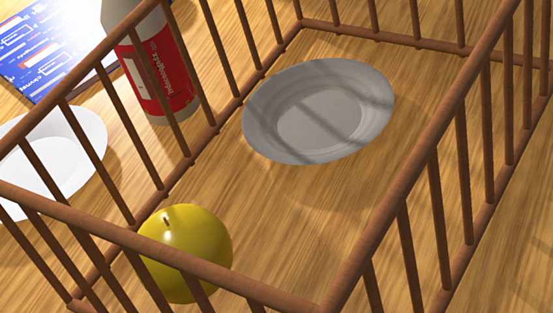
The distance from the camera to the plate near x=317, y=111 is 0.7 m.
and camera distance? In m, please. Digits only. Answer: 0.7
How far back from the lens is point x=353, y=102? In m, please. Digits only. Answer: 0.698
